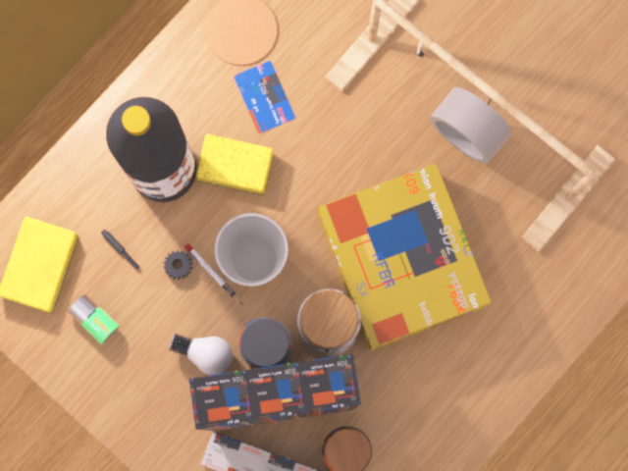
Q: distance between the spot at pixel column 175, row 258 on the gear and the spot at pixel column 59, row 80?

about 0.77 metres

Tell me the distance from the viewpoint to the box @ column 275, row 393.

about 1.62 metres

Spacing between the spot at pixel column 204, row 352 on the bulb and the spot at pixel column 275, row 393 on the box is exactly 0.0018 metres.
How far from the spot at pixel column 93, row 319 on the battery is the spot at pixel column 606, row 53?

about 0.76 metres

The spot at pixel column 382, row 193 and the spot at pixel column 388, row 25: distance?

about 0.24 metres

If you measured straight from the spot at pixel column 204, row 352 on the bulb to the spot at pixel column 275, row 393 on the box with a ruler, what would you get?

I think there's been a mix-up: it looks like 0.28 metres, not 0.0018 metres.

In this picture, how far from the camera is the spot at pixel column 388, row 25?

about 1.98 metres

